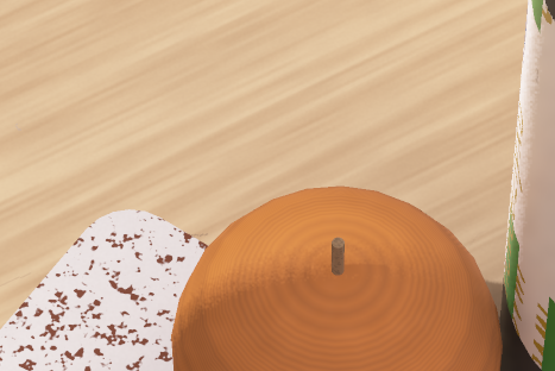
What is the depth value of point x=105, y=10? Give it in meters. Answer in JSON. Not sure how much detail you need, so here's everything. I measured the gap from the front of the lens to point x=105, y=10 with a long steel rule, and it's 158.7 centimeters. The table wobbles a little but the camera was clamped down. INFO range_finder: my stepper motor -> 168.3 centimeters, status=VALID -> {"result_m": 1.587}
